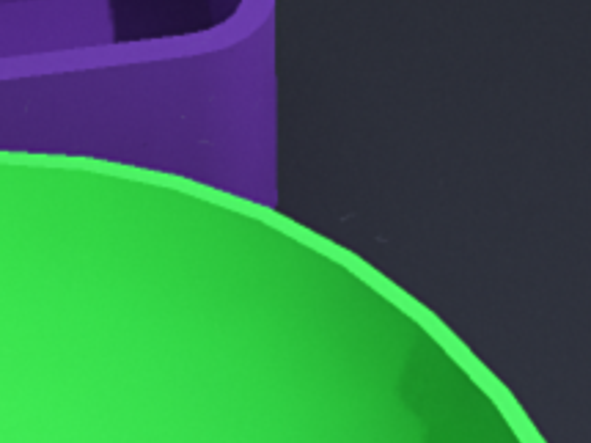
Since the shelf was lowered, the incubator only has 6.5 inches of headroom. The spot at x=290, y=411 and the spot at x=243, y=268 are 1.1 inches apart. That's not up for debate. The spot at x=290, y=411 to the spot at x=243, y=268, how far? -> 1.1 inches
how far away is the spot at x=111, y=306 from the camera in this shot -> 9.4 inches
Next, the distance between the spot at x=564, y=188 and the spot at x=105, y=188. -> 5.7 inches
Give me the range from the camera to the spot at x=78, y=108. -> 10.4 inches
